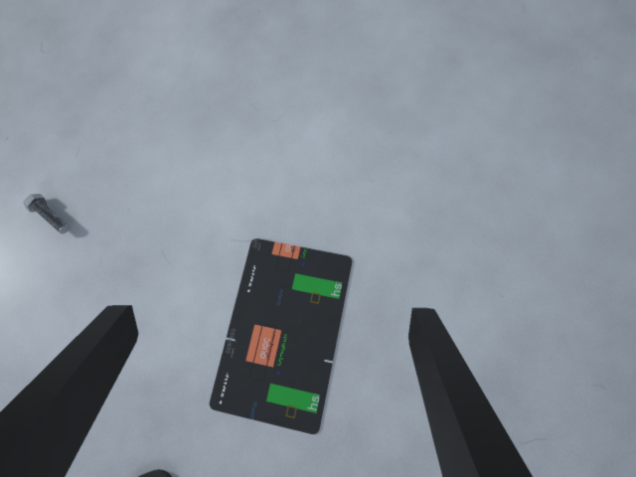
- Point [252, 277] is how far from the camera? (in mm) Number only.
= 209
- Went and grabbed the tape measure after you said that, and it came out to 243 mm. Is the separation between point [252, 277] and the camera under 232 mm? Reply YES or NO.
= NO.
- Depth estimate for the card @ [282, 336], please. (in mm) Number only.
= 233
